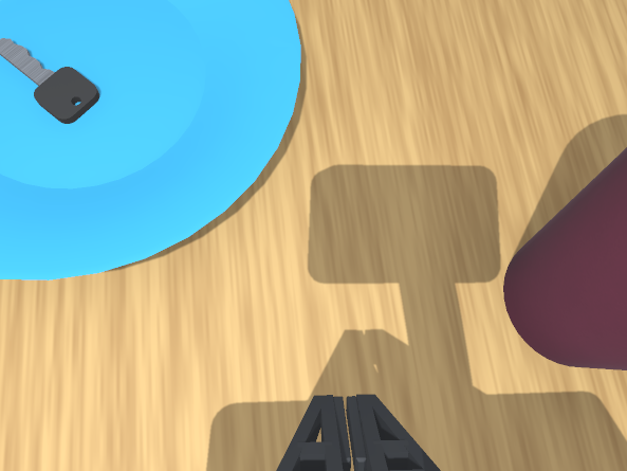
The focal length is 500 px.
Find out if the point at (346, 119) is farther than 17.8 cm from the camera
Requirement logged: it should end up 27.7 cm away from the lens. Yes.
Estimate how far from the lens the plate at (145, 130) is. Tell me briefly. Close to 20.5 cm.
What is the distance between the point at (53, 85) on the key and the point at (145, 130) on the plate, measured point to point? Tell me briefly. Straight line: 4.2 cm.
